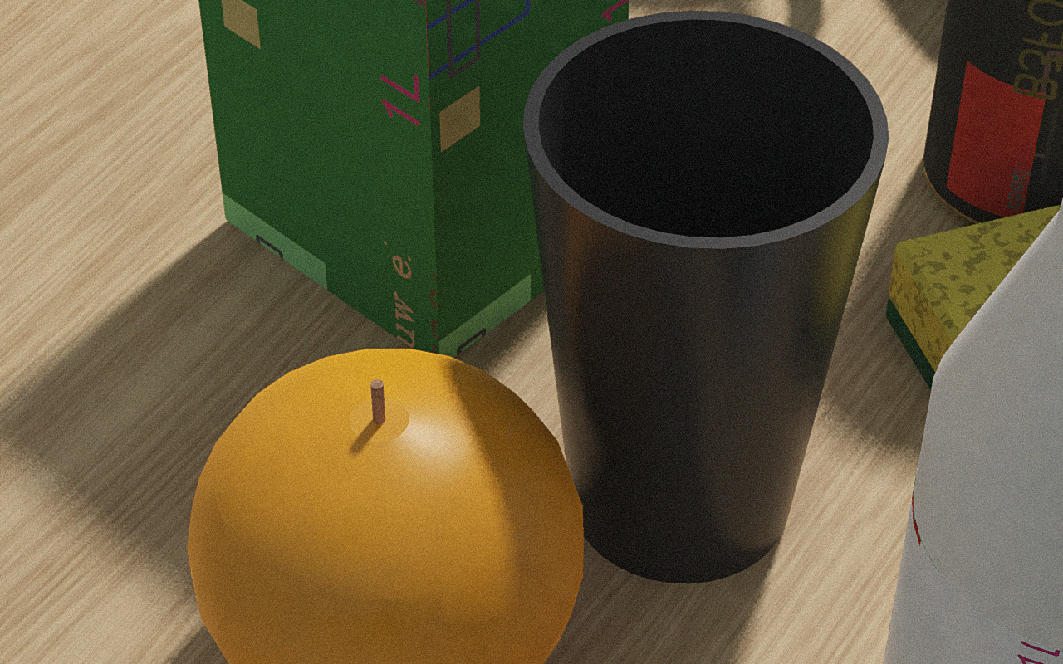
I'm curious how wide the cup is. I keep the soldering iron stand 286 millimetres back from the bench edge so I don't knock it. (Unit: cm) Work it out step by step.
Distance ≈ 48.6 cm
Edges: (539, 253), (837, 334)
Span in the image = sqrt((837 - 539)^2 + (334 - 253)^2) = 309 px
Focal length ≈ 2400 px
True span = distance * span in the image / focal length = 48.6 * 309 / 2400 = 6.3 cm
